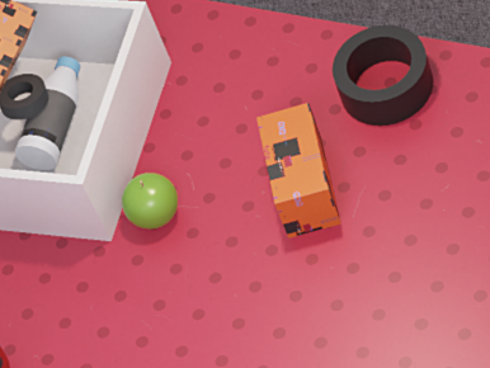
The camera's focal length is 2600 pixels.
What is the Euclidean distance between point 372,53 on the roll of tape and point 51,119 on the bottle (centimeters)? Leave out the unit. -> 39
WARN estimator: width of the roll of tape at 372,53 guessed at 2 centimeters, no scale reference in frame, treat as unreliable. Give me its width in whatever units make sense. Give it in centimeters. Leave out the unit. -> 11
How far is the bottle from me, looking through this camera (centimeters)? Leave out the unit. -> 312
